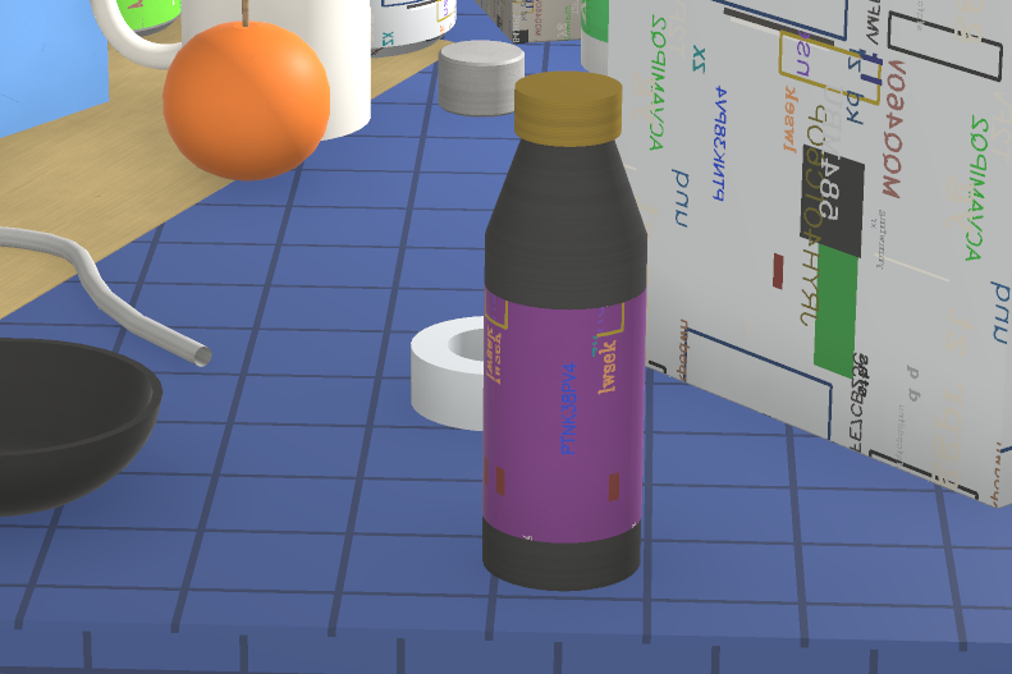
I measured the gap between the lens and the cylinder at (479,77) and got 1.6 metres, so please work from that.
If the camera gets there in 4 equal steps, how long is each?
That would be 0.4 metres.
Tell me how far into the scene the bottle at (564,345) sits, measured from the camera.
1.15 metres.
